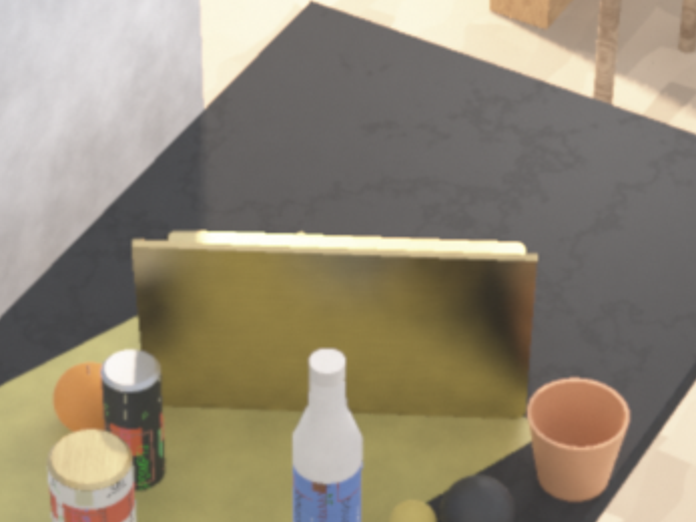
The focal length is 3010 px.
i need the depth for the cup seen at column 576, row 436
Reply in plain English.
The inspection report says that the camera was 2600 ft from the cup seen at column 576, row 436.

Roughly 9.1 ft. The 2600 ft figure must have the wrong number or unit.

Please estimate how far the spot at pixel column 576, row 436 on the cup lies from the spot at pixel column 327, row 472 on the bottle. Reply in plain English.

~1 ft

